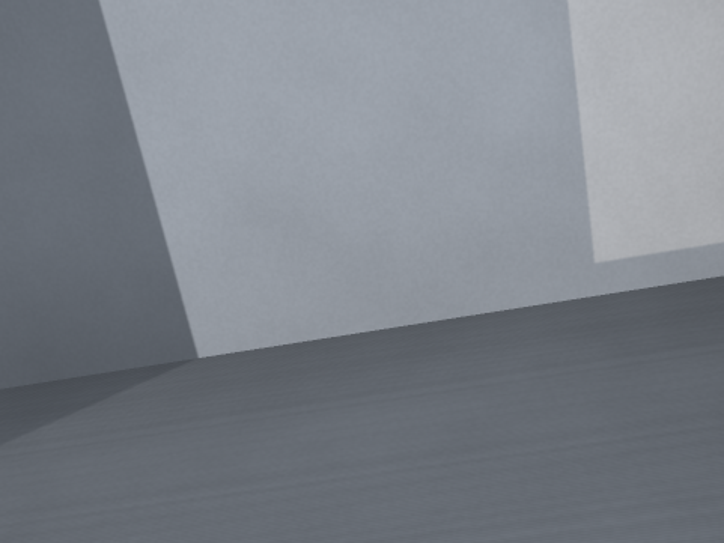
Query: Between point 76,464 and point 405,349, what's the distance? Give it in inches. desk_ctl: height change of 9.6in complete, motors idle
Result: About 2.2in.
